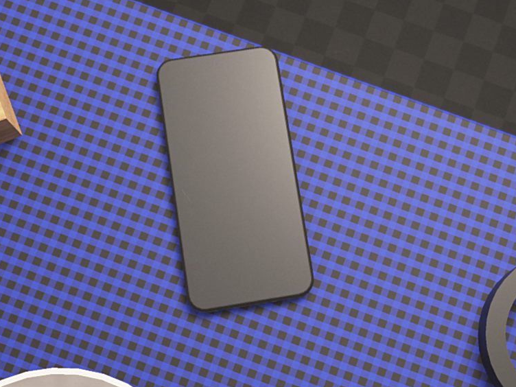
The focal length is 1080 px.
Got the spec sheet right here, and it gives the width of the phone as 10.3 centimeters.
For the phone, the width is 10.3 centimeters.
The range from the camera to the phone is 88.2 centimeters.
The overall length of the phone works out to 21.3 centimeters.
